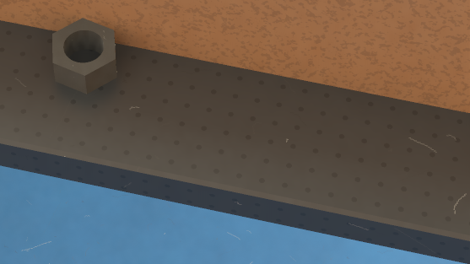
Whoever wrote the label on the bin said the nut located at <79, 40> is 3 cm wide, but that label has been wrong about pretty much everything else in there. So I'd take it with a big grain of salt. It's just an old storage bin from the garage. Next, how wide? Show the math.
Depth ≈ 60.6 cm
Endpoints: (52, 57), (114, 53)
Size in the image = √((114 - 52)² + (57 - 53)²) = 62 px
Focal length ≈ 1180 px
Real size = depth · size in the image / focal length = 60.6 · 62 / 1180 = 3.2 cm
